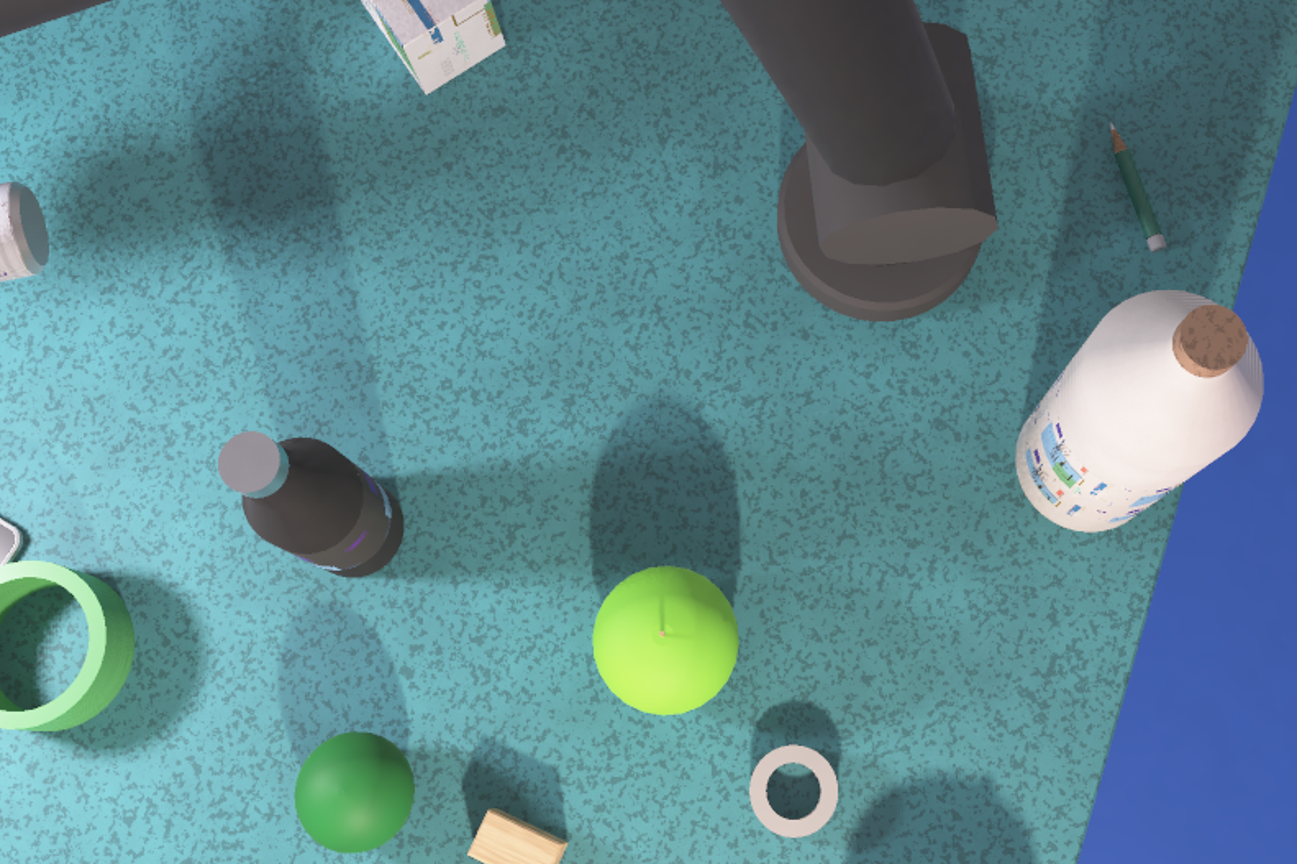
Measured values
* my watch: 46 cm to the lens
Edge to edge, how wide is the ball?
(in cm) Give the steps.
Distance: about 96.8 cm
Opposite edges: (311, 836), (397, 750)
Size in the image = sqrt((397 - 311)^2 + (836 - 750)^2) = 122 px
Focal length: about 1740 px
True size = distance * size in the image / focal length = 96.8 * 122 / 1740 = 6.8 cm
